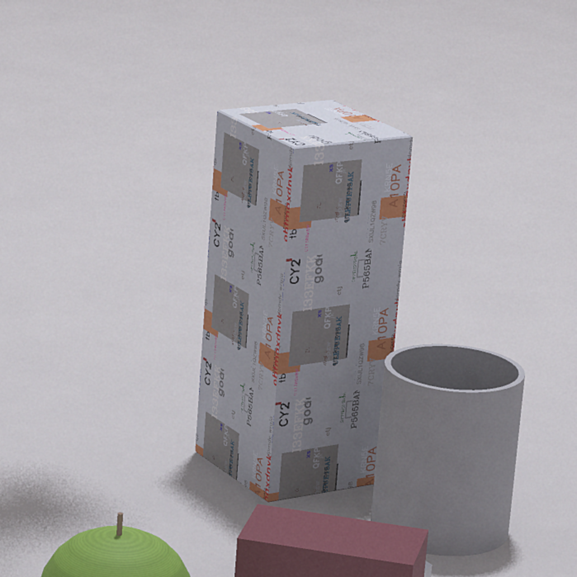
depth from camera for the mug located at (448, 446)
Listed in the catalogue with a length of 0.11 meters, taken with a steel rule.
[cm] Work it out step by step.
True size ≈ 11.0 cm (given)
Opposite edges: (436, 555), (457, 345)
Size in pixels = sqrt((457 - 436)^2 + (555 - 345)^2) = 211 px
Focal length ≈ 2780 px
Depth = focal length * true size / size in pixels = 2780 * 11.0 / 211 = 144.9 cm
